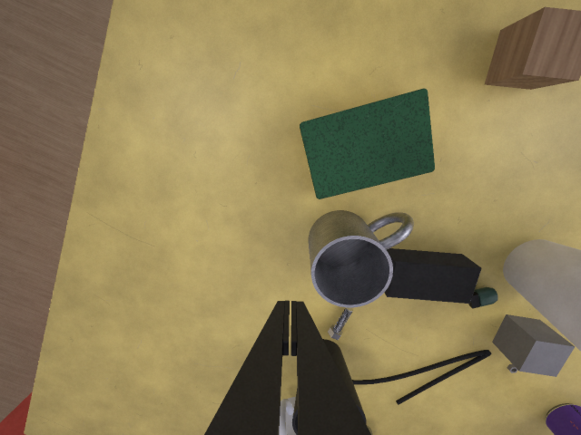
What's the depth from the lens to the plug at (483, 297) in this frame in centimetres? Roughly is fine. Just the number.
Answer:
30
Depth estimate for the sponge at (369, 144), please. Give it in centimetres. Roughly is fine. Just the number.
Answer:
23
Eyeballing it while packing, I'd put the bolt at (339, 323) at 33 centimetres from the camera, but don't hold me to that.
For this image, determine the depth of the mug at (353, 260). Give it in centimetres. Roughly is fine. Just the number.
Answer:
30
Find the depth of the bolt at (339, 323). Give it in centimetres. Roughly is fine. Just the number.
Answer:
32
